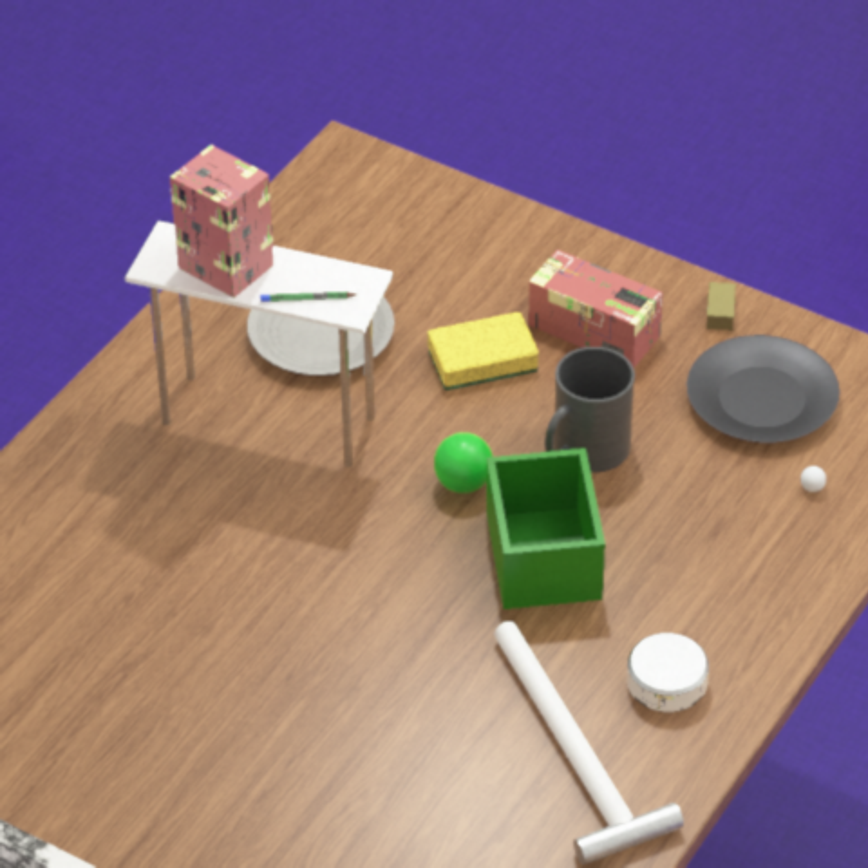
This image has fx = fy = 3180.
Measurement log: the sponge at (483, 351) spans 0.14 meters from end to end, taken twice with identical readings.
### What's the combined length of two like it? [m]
0.28

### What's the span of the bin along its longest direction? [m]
0.2

